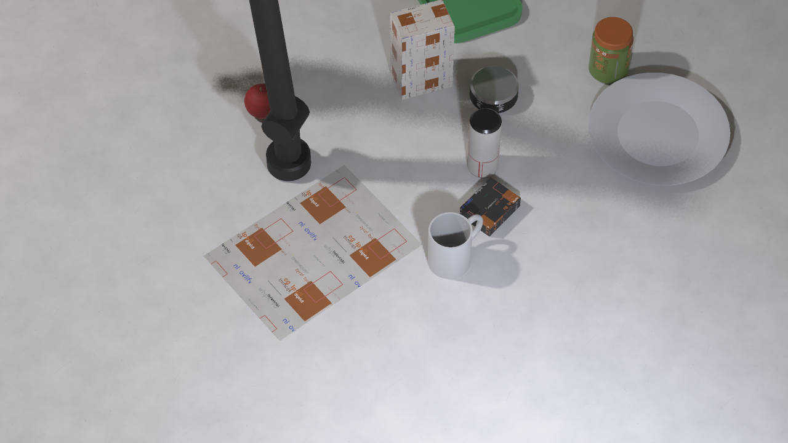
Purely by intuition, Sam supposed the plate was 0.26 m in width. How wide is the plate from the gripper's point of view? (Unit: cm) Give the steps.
Distance from the camera ≈ 335.2 cm
Edges: (588, 129), (729, 129)
Apparent size = 729 - 588 = 141 px
Focal length ≈ 1940 px
Real size = distance from the camera * apparent size / focal length = 335.2 * 141 / 1940 = 24.4 cm
